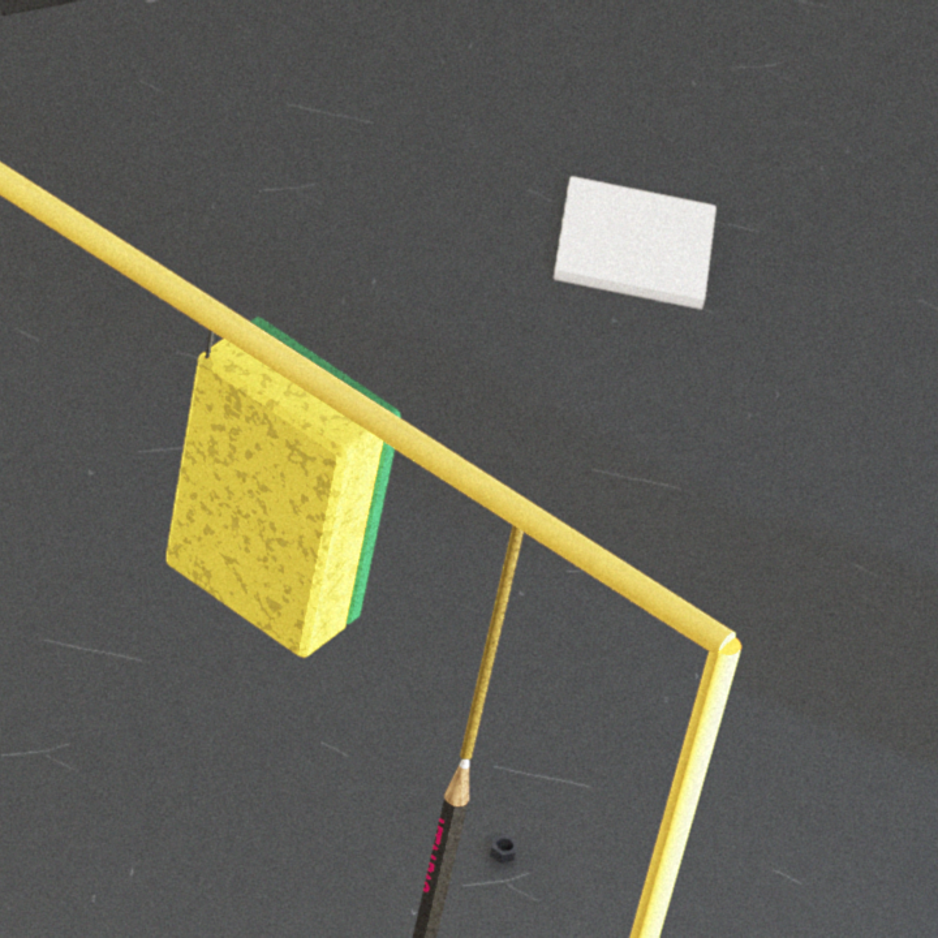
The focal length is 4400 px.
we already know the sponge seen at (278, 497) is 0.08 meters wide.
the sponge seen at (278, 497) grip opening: 0.08 meters
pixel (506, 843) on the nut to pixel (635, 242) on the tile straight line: 0.5 meters
